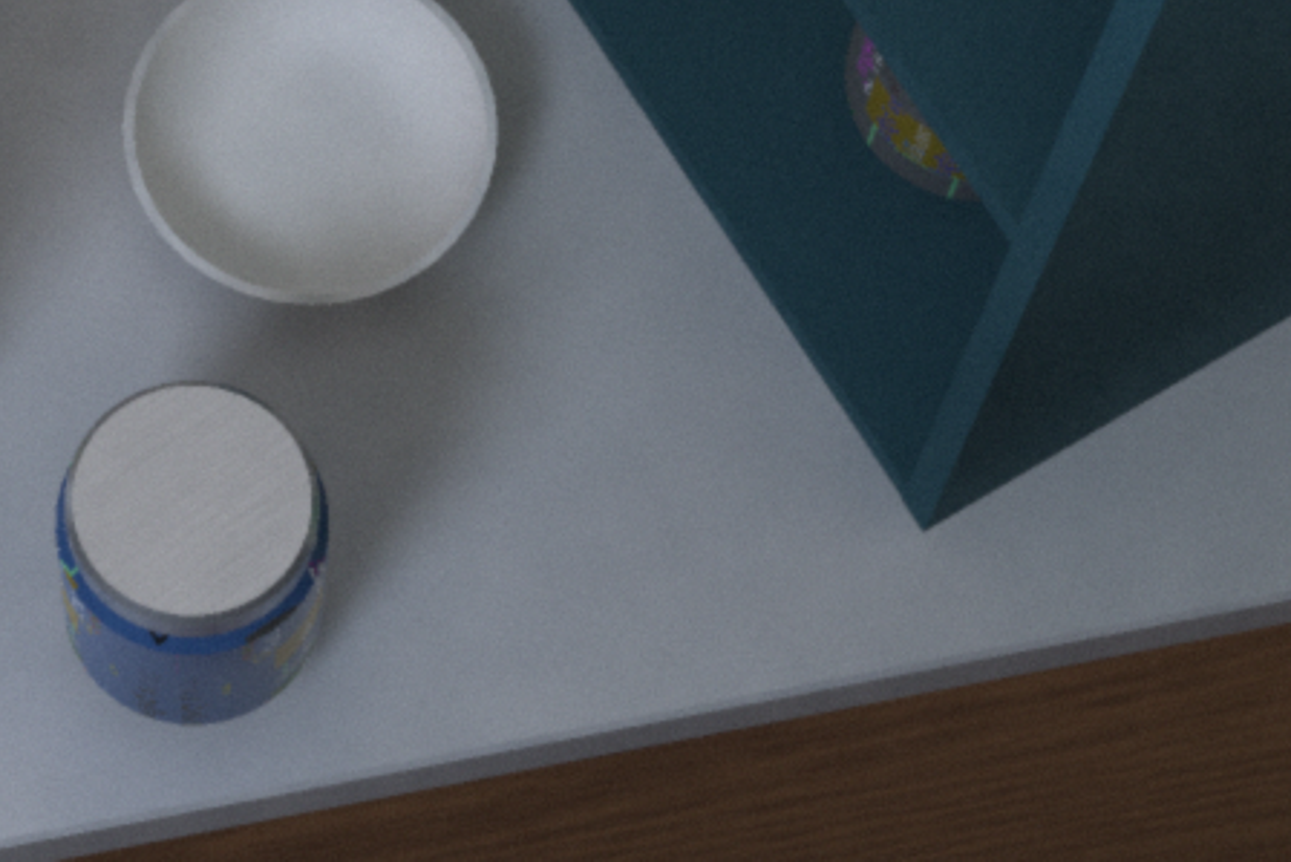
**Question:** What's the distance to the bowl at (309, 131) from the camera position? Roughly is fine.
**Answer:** 141 cm

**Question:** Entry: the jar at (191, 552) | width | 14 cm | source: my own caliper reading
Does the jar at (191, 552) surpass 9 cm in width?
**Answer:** yes

